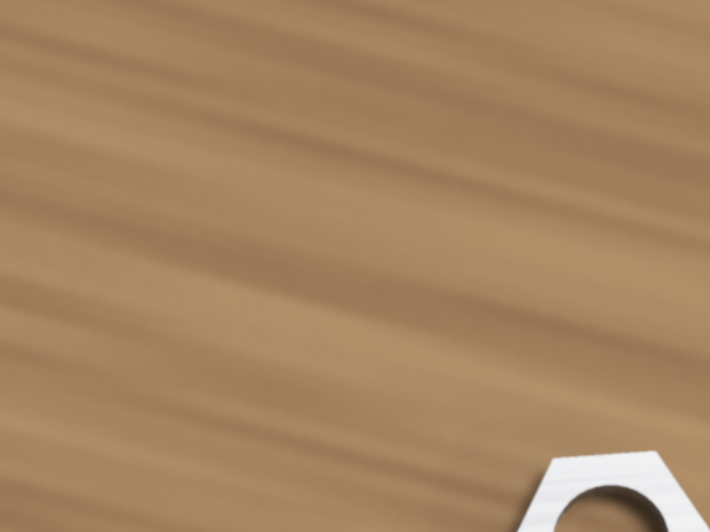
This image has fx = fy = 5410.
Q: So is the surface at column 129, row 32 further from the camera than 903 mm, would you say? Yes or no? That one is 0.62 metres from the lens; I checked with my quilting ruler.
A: No
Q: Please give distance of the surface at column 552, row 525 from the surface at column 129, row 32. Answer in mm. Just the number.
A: 76
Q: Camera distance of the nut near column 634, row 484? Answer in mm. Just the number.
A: 601
